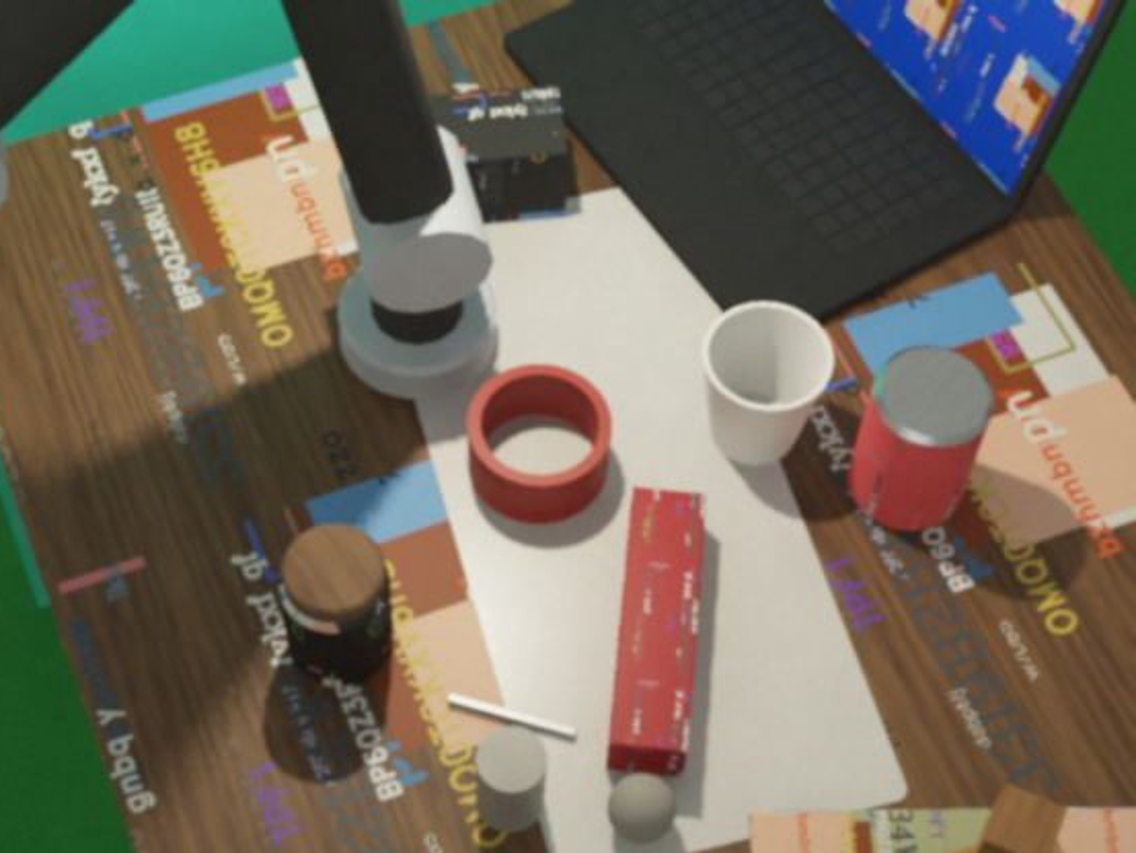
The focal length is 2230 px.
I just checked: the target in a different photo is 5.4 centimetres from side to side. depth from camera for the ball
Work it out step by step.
True size ~ 3.9 cm
Edge pixels: (607, 808), (674, 808)
Apparent size = 674 - 607 = 67 px
Distance = focal length * true size / apparent size = 2230 * 3.9 / 67 = 129.8 cm
